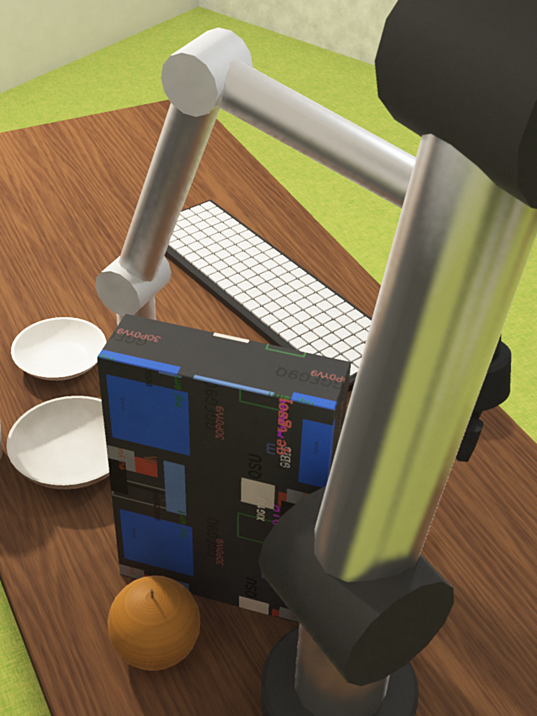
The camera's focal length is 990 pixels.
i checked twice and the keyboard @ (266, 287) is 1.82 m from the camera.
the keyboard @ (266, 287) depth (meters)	1.82
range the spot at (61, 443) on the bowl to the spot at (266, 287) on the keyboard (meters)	0.5
